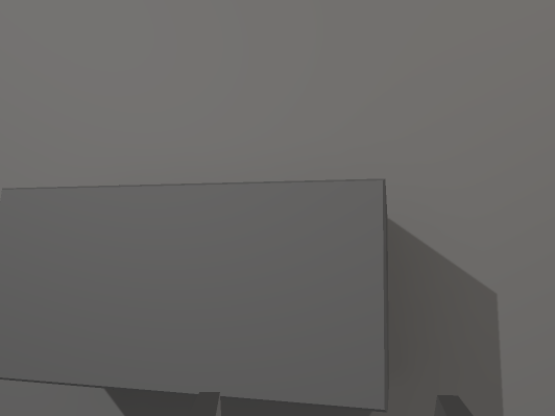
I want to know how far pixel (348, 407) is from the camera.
Estimated at 14cm.
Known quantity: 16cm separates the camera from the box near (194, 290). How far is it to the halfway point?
It works out to 8cm.
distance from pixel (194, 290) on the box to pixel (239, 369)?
I get 3cm.
